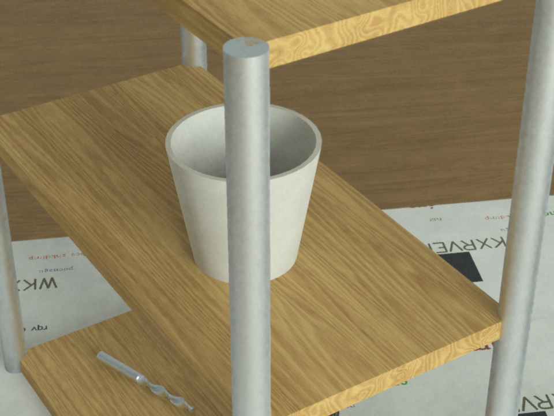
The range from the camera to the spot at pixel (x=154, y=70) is 3.053 metres.
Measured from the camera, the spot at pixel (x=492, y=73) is 3.038 metres away.
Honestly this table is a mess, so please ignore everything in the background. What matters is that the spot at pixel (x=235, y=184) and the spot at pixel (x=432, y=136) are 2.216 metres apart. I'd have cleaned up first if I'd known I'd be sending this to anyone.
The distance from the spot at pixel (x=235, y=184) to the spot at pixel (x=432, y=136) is 2.216 metres.
